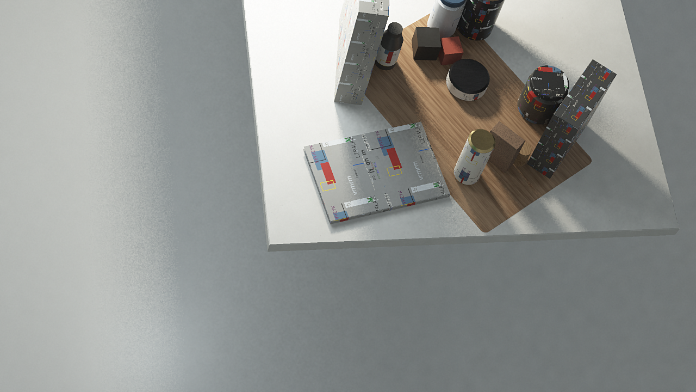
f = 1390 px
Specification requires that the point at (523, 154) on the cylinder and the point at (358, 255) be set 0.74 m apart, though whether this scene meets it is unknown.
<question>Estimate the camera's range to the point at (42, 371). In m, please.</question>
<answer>3.21 m.</answer>
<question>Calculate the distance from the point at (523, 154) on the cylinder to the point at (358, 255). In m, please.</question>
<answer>0.84 m.</answer>
